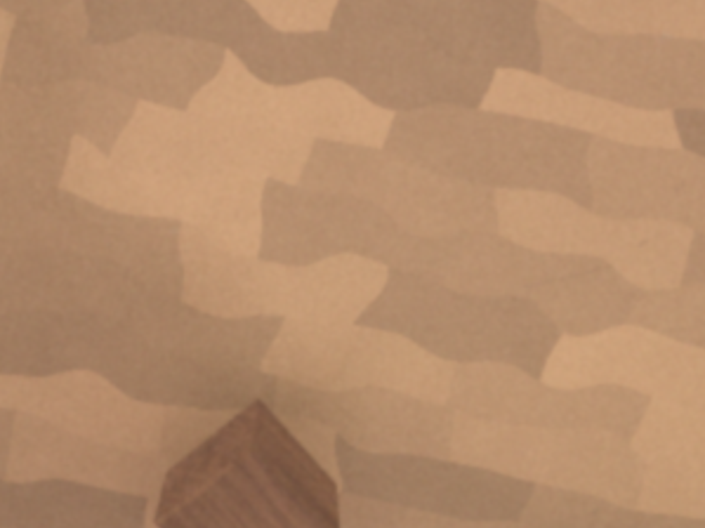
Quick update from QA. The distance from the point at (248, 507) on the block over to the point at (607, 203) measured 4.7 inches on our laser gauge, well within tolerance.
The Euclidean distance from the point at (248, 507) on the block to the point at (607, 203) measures 4.7 inches.
